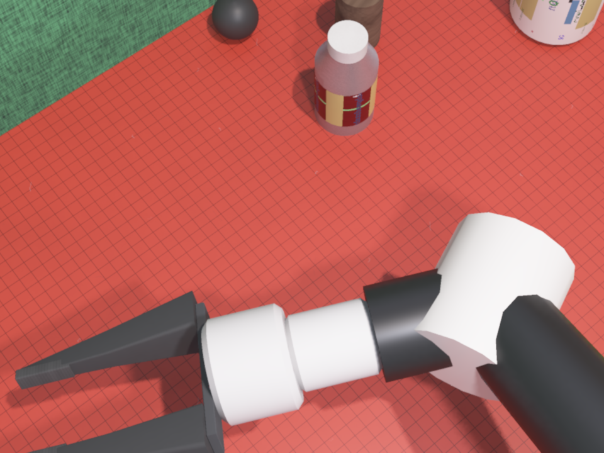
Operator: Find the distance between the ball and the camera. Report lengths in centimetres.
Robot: 79.9
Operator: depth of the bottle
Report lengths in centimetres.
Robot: 72.7
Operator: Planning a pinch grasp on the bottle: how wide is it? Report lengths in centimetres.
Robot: 4.8
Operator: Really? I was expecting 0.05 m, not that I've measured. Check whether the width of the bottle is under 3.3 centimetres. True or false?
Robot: false
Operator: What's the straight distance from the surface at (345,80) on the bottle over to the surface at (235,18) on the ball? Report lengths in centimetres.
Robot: 13.2
